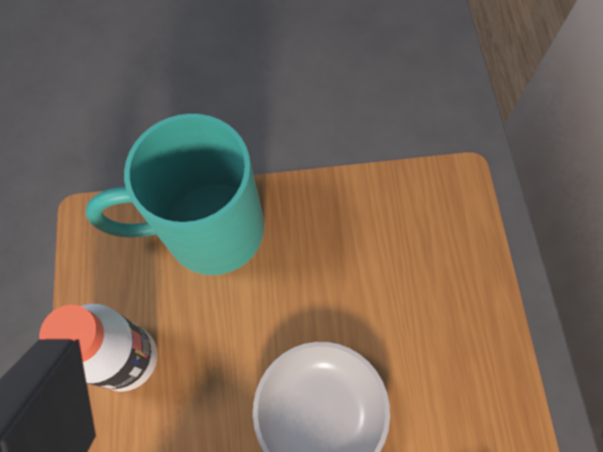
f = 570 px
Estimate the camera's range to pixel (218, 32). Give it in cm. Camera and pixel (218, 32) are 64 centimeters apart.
Based on your figure, 64 centimeters.

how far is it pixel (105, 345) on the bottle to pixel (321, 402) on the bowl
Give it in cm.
It comes to 18.9 centimeters.

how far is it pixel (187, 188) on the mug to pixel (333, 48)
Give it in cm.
Straight line: 22.7 centimeters.

